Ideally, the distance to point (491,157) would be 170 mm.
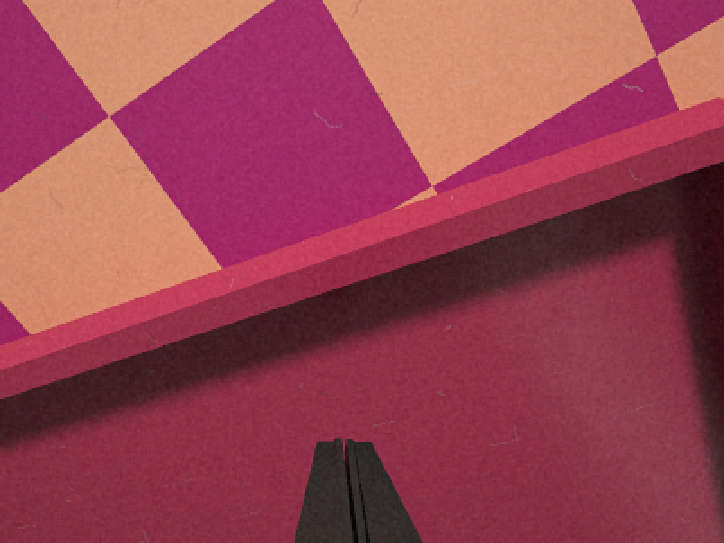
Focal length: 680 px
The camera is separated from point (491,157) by 143 mm.
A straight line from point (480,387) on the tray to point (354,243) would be 51 mm long.
